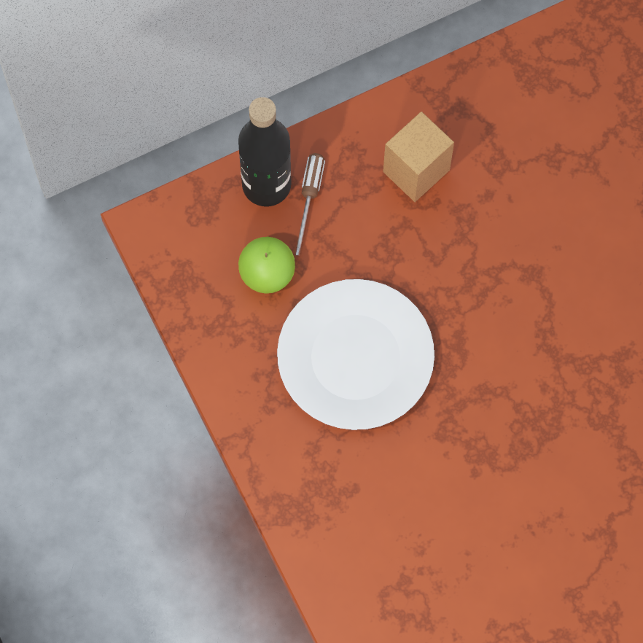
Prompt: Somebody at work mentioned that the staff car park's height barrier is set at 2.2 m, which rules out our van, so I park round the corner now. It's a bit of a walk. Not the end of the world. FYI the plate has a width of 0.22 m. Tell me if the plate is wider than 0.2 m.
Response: yep

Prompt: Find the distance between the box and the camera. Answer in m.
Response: 3.14 m

